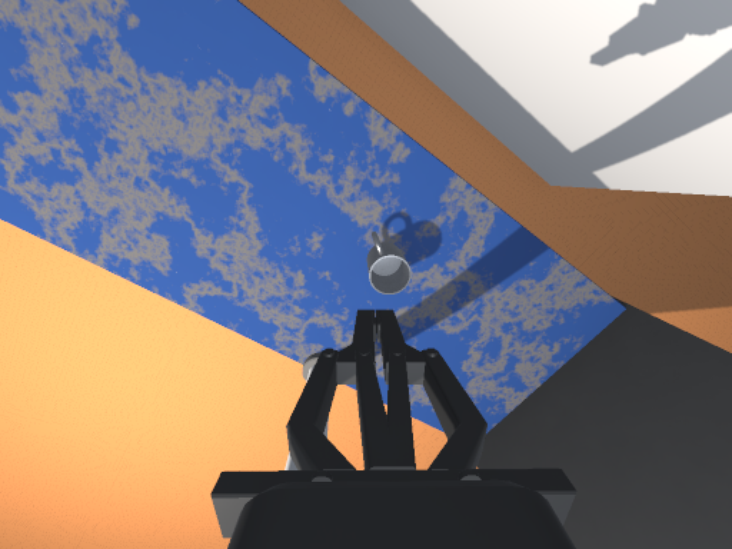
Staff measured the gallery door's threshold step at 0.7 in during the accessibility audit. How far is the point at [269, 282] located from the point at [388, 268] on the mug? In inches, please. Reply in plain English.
Close to 9.9 in.
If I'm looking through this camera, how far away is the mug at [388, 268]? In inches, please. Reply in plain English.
The depth is 21.3 in.
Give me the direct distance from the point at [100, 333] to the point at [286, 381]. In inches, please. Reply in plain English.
Just about 36 in.
